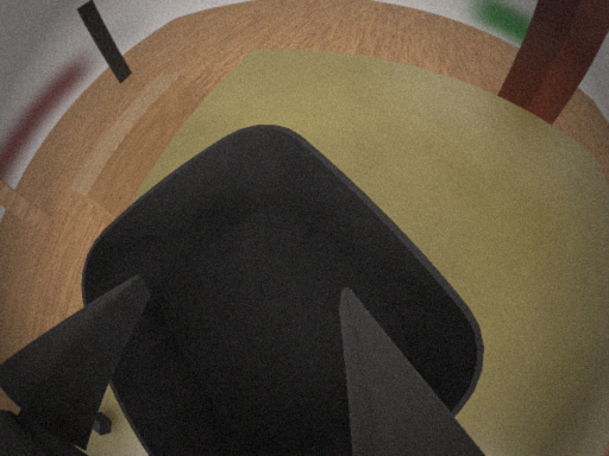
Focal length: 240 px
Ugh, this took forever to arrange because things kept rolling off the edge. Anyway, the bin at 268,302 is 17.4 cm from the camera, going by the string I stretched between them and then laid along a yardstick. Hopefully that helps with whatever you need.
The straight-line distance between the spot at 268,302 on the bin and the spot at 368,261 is 8.1 cm.
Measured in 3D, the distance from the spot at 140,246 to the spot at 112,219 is 134.9 cm.
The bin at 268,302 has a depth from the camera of 17.4 cm.
